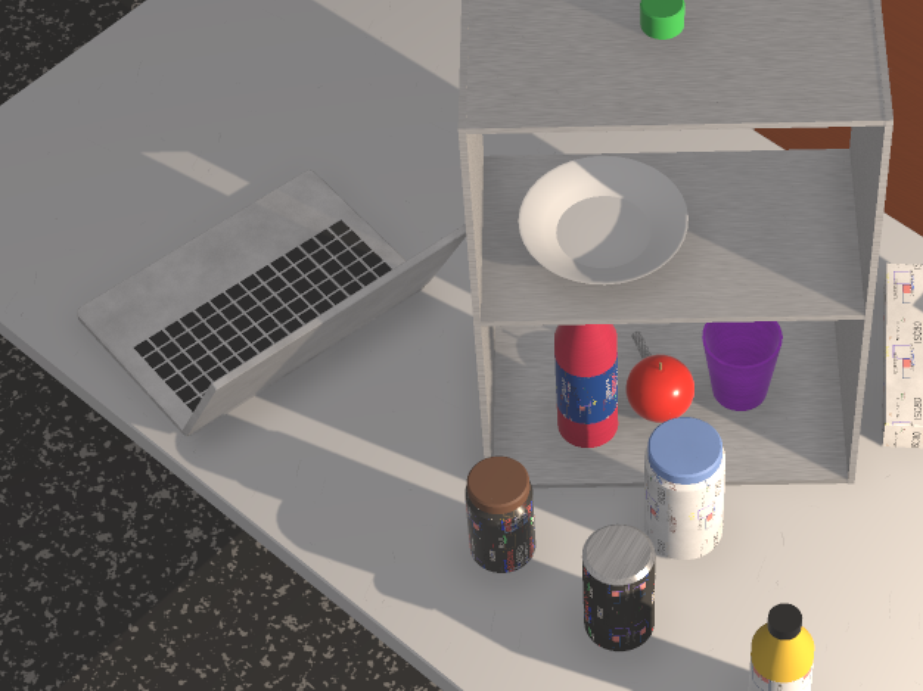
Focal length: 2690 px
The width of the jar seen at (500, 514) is 0.06 m.
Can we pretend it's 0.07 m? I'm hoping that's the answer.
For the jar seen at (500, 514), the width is 0.06 m.
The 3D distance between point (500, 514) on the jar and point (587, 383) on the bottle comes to 0.16 m.
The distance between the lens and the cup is 2.68 m.
